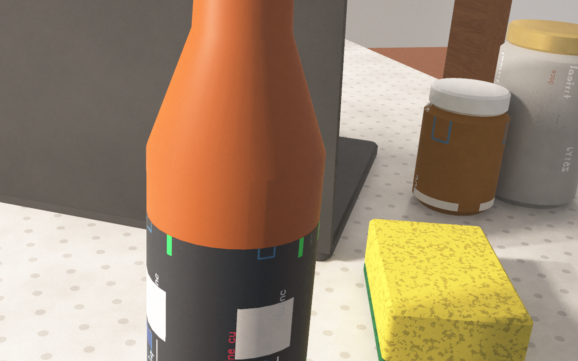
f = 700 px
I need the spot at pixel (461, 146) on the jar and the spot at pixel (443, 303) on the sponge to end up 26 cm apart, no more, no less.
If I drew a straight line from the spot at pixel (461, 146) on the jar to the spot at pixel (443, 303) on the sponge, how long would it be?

19 cm.

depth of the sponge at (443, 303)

35 cm.

